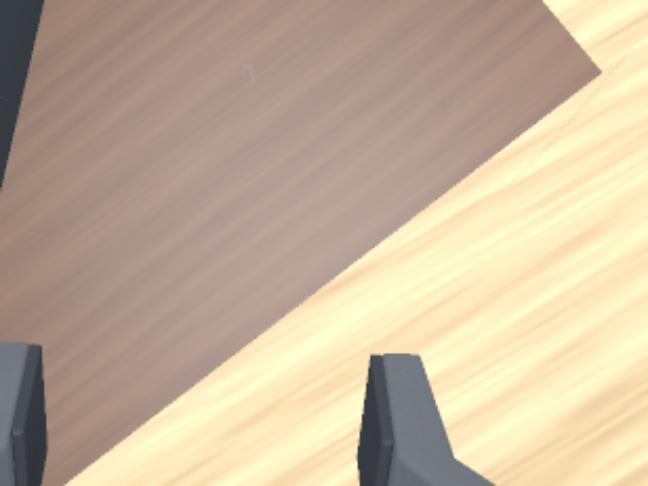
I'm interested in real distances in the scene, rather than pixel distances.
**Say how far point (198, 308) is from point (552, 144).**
roughly 8.9cm

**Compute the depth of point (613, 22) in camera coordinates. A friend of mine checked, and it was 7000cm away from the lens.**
Roughly 28.4cm. The 7000cm figure must have the wrong number or unit.

